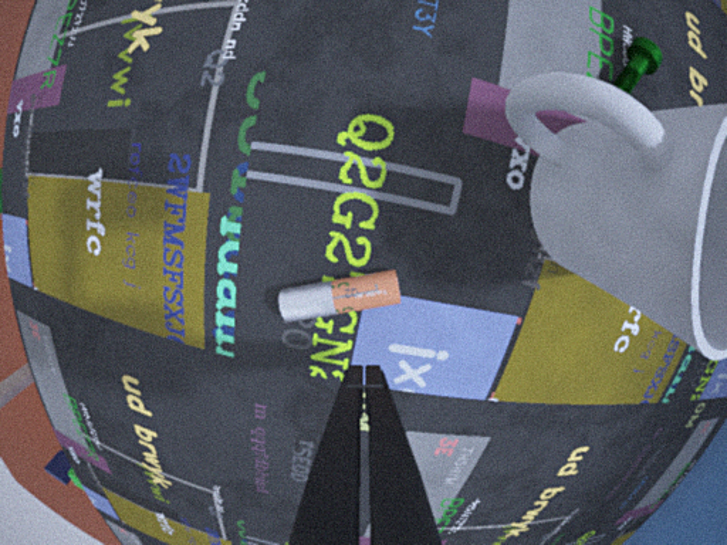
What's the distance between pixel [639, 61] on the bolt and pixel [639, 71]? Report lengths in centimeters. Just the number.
0.6
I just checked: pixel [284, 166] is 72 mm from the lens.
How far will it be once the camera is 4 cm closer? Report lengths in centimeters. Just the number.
3.2
